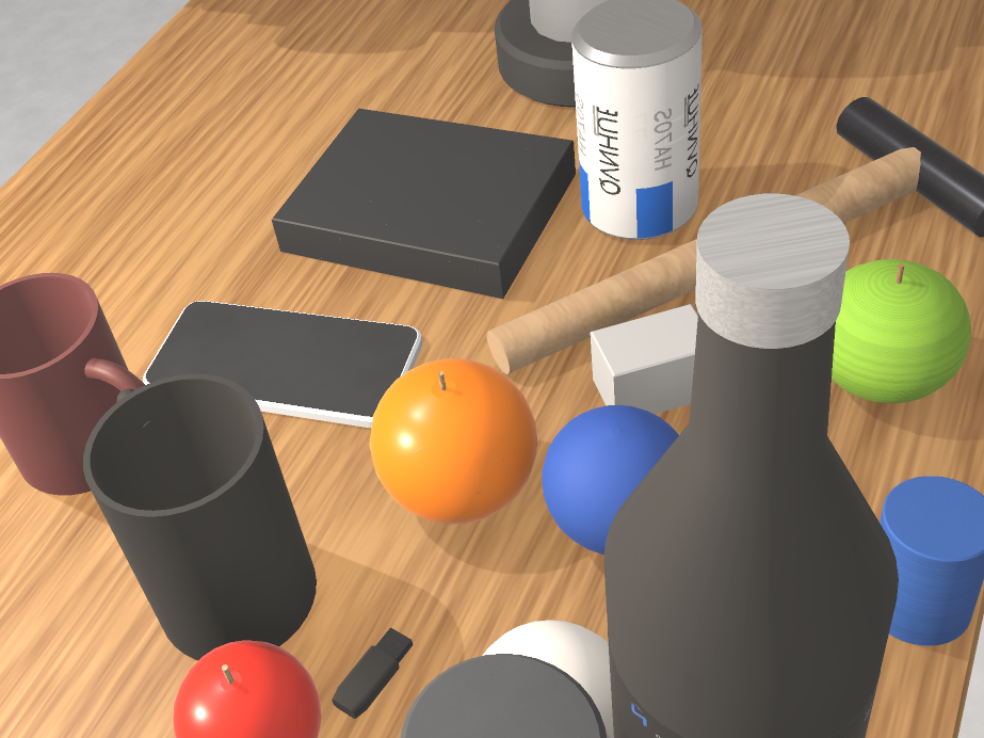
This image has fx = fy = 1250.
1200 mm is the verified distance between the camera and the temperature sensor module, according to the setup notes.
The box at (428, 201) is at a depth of 727 mm.
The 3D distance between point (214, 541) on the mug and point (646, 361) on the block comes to 229 mm.
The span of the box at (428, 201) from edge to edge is 150 mm.
